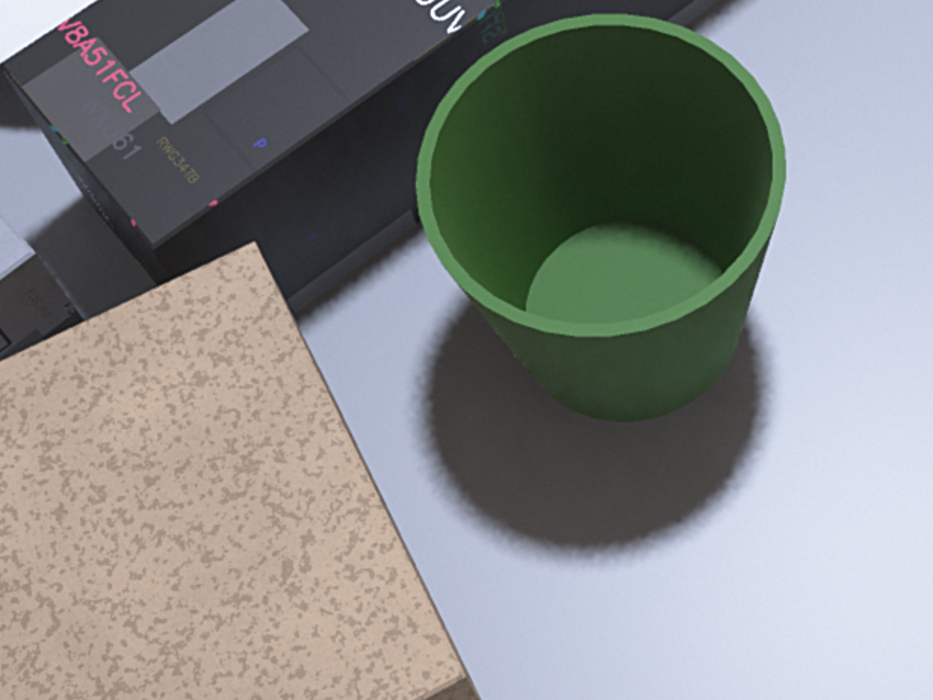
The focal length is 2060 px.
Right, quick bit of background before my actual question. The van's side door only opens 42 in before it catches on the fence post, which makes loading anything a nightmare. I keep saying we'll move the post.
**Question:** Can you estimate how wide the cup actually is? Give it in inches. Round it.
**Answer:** 3 in.

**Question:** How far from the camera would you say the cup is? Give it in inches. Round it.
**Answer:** 21 in.

